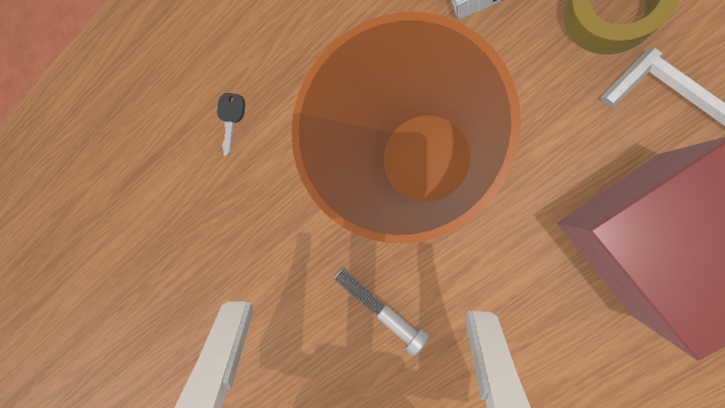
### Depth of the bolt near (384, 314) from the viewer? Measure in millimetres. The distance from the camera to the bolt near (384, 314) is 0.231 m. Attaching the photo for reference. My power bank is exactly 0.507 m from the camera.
231

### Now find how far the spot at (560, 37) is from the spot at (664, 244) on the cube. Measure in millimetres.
128

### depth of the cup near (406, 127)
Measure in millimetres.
236

